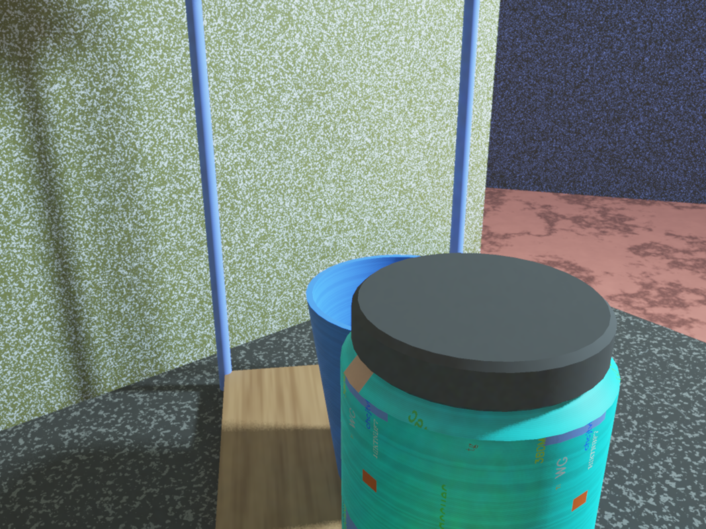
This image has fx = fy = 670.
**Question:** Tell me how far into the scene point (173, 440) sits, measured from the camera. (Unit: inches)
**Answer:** 15.5

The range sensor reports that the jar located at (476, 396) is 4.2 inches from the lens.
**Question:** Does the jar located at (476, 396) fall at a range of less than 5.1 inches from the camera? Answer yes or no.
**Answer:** yes

